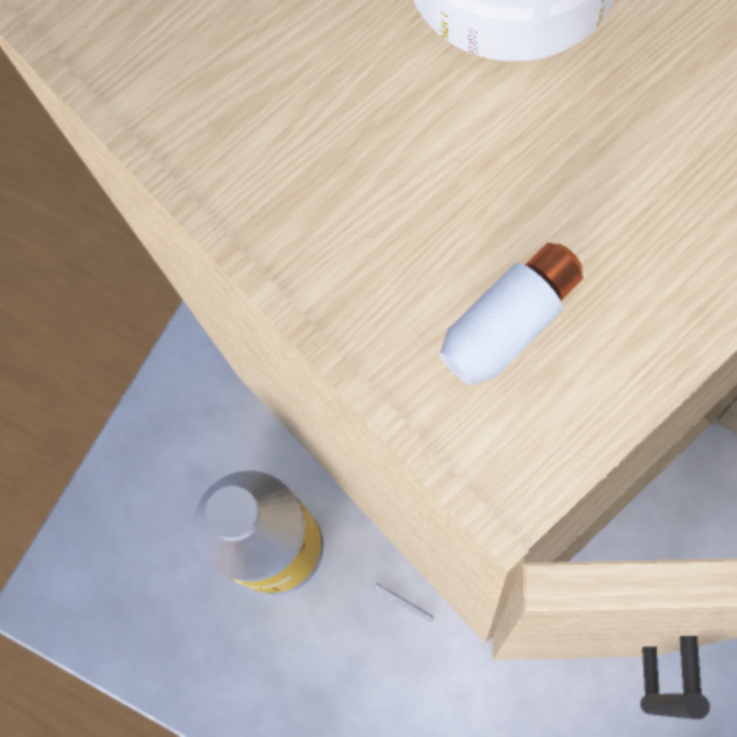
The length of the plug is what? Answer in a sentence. The span of the plug along its longest direction is 0.051 m.
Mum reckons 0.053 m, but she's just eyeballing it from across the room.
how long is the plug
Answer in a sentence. The span of the plug along its longest direction is 0.051 m.
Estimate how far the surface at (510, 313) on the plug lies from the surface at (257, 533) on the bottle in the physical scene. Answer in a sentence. The Euclidean distance from the surface at (257, 533) on the bottle to the surface at (510, 313) on the plug measures 0.393 m.
